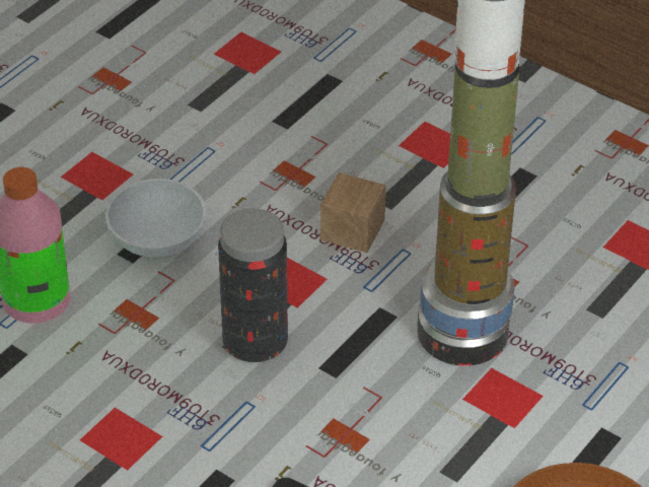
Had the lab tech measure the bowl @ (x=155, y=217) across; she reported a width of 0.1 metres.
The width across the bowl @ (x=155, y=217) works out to 0.1 metres.
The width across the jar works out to 0.06 metres.
